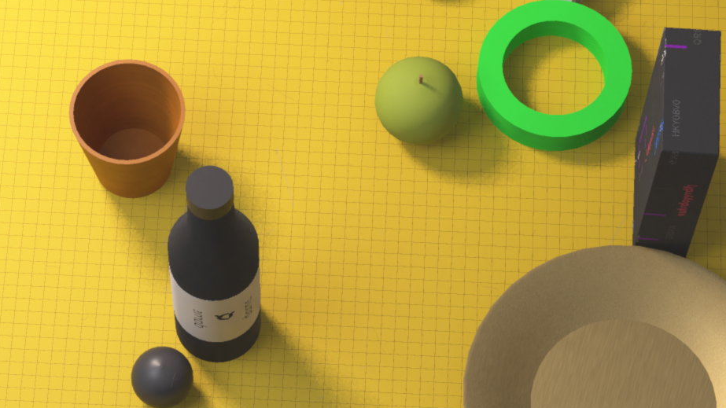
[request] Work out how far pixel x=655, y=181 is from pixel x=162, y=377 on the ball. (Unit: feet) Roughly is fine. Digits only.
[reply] 1
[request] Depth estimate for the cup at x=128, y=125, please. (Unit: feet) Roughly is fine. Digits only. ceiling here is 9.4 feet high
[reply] 7
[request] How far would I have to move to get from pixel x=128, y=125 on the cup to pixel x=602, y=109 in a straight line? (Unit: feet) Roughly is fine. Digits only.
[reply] 1
